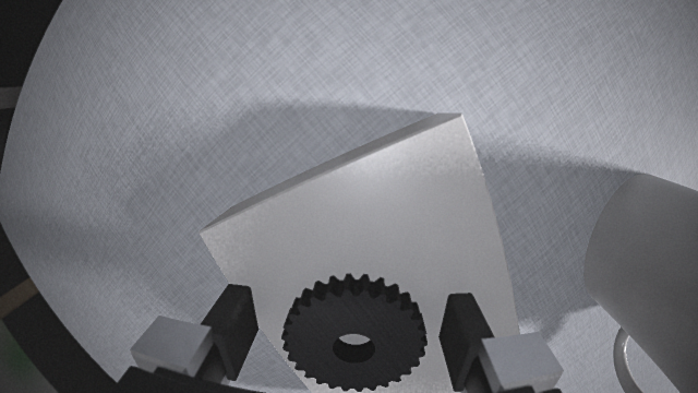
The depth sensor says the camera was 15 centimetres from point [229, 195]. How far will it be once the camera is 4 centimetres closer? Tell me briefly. Going by the figure you gave, it's 11 centimetres.
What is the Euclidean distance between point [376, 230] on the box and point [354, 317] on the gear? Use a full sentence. Taking depth into account, point [376, 230] on the box and point [354, 317] on the gear are 3.4 centimetres apart.
